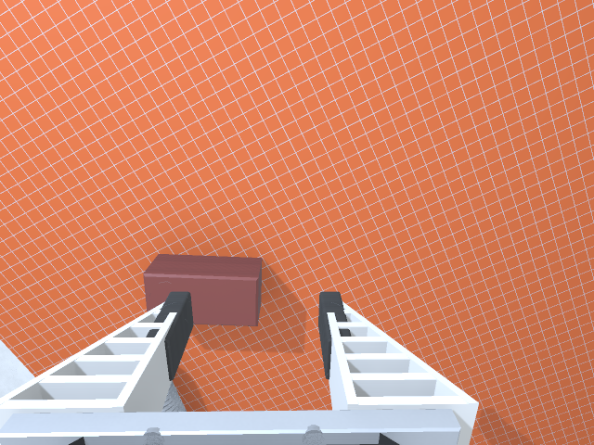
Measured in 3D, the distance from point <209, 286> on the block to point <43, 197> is 11.6 cm.
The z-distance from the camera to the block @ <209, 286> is 21.9 cm.
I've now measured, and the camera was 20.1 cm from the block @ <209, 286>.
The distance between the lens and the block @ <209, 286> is 20.1 cm.
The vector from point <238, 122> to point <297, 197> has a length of 5.1 cm.
